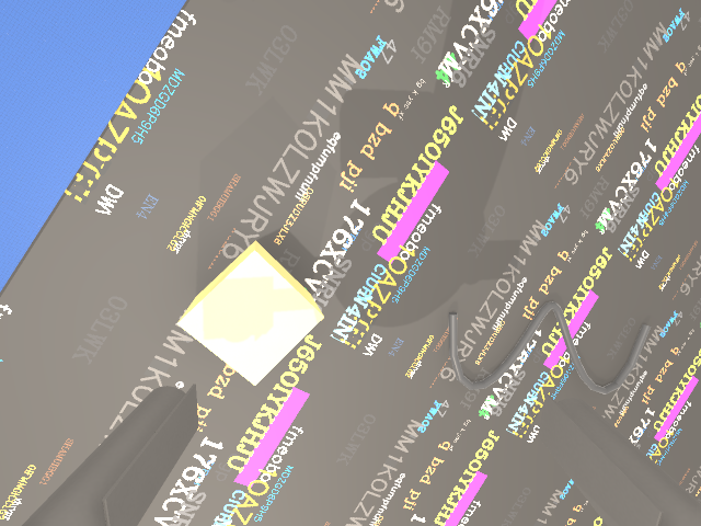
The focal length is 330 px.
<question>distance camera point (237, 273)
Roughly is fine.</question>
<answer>14cm</answer>
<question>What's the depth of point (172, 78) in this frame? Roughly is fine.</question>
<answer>16cm</answer>
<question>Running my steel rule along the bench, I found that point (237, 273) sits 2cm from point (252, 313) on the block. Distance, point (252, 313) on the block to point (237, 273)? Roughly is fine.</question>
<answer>2cm</answer>
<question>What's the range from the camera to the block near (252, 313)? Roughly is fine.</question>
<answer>15cm</answer>
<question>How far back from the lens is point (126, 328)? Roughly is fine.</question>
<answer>18cm</answer>
